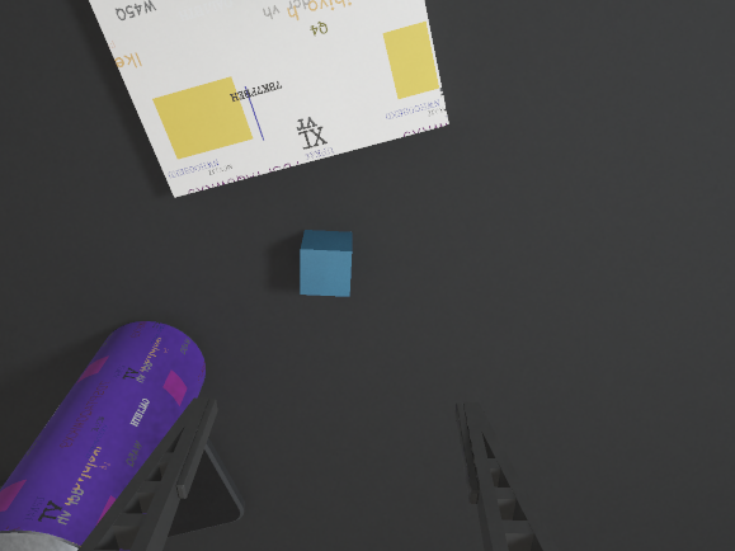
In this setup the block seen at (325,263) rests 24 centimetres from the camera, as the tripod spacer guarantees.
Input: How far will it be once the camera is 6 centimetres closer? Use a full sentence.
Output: That would be 18 centimetres.
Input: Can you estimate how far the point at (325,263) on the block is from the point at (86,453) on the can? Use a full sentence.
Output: A string stretched from the point at (86,453) on the can to the point at (325,263) on the block would measure 10.9 centimetres.
